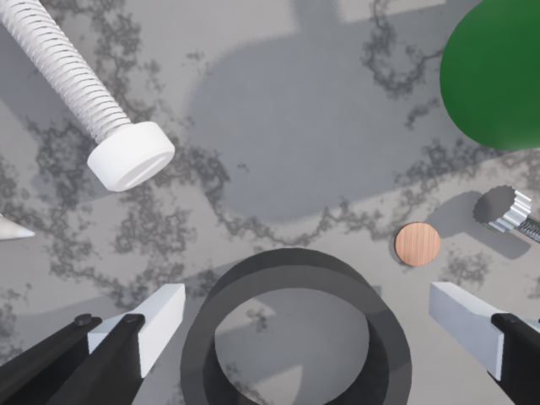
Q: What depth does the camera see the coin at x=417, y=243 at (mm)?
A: 130
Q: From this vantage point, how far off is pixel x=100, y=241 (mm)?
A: 133
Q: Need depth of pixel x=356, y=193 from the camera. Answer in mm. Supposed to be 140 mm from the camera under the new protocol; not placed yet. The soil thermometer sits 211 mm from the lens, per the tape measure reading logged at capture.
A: 129
